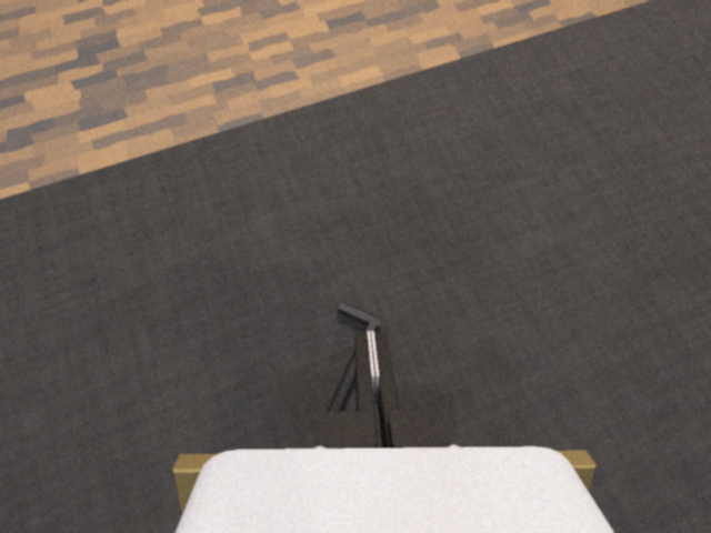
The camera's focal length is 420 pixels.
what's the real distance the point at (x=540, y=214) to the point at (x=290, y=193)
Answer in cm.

16.1 cm.

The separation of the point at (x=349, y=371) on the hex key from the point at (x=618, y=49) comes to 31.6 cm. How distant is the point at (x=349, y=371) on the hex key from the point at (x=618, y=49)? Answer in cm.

31.6 cm.

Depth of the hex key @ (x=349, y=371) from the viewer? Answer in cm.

22.4 cm.

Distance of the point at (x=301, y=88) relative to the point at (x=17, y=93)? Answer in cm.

84 cm.

